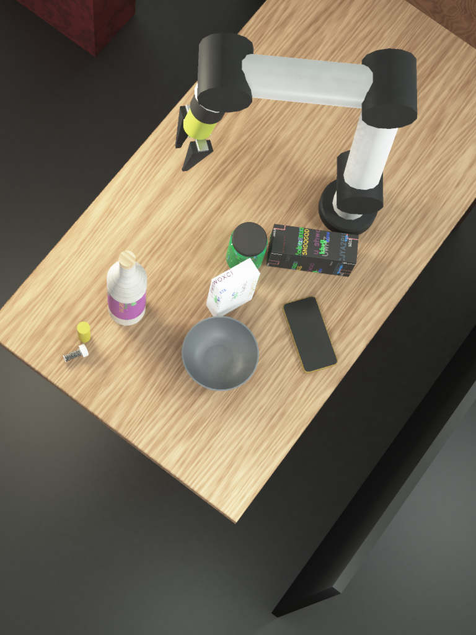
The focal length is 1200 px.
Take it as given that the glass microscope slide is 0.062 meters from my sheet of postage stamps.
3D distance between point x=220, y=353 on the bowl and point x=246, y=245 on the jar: 0.2 meters
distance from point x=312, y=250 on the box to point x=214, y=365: 0.3 meters
